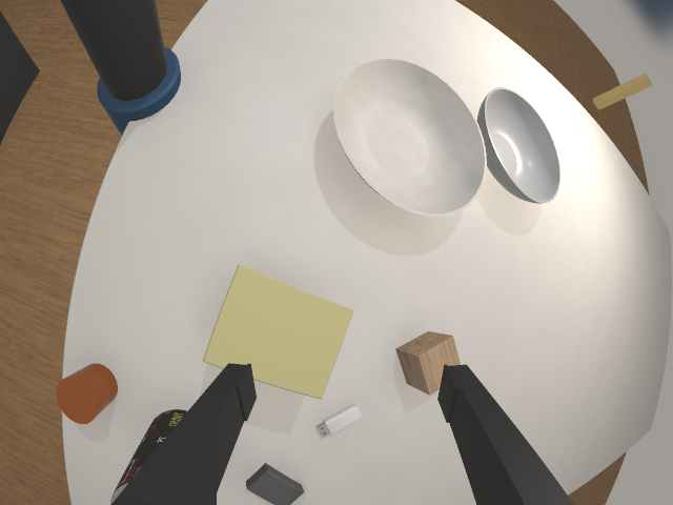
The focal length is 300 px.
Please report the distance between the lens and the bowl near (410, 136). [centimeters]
about 32.3cm
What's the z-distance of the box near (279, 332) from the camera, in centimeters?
about 18.2cm
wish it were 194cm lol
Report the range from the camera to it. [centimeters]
about 18.2cm
